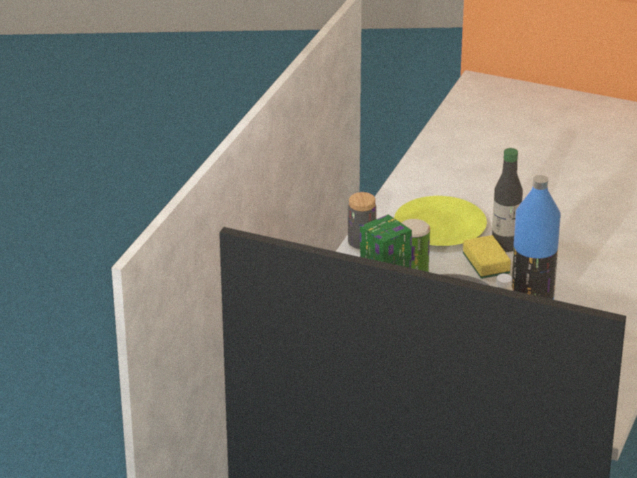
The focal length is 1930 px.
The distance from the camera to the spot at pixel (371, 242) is 12.3 ft.
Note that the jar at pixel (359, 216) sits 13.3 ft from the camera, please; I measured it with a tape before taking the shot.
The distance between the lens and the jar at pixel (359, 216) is 13.3 ft.
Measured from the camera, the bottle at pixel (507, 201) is 13.2 ft away.
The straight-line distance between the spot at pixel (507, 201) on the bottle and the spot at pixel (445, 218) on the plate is 0.7 ft.
